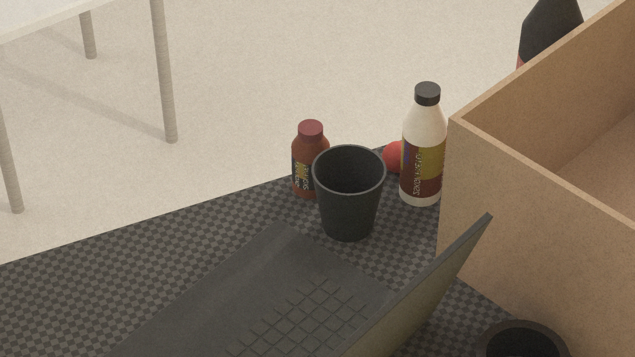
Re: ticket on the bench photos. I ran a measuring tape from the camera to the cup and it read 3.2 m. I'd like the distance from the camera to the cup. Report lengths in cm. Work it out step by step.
Depth ≈ 320.0 cm (as stated)
Answer: 320.0 cm
